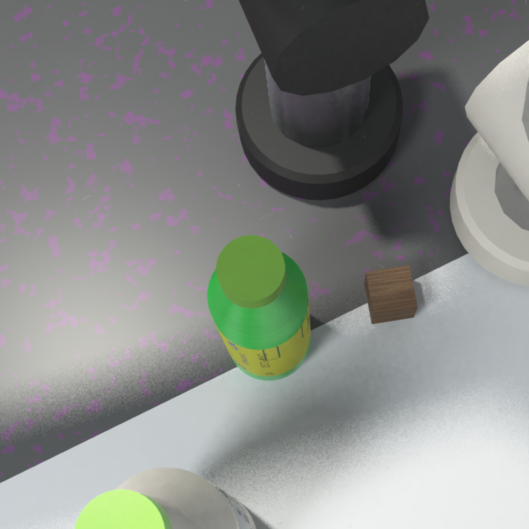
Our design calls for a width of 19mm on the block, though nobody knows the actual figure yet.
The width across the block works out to 27mm.
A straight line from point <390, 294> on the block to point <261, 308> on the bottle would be 128mm long.
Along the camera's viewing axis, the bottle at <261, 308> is 441mm out.
